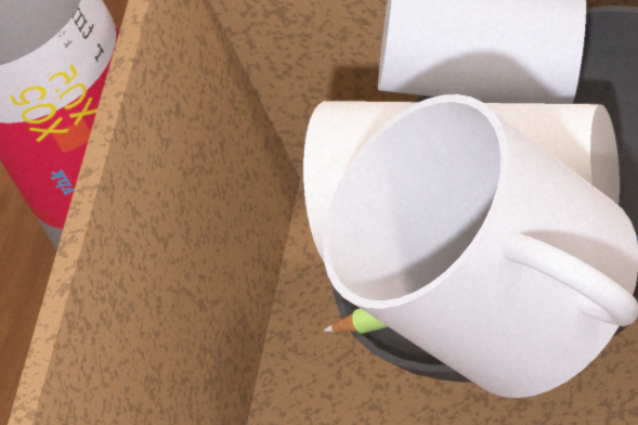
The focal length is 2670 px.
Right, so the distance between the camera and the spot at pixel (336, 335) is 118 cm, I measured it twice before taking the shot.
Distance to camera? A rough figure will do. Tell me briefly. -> 118 cm.
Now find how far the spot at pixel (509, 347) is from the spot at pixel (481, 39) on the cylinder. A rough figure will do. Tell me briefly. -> 16 cm
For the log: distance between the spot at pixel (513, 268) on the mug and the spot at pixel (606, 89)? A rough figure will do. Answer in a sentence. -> I get 20 cm.
